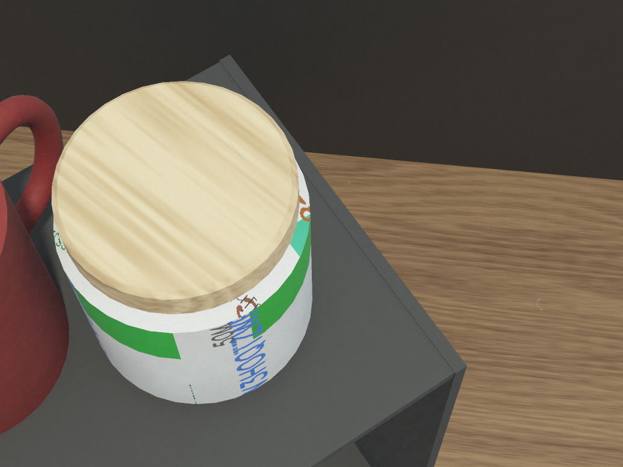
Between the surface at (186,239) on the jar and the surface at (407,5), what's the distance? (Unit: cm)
My estimate is 30.3 cm.
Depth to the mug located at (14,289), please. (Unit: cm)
35.6 cm from the camera.
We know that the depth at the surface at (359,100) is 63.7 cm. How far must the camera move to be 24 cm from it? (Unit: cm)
That comes to 39.7 cm.
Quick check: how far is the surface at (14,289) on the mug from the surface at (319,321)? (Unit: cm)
I get 11 cm.
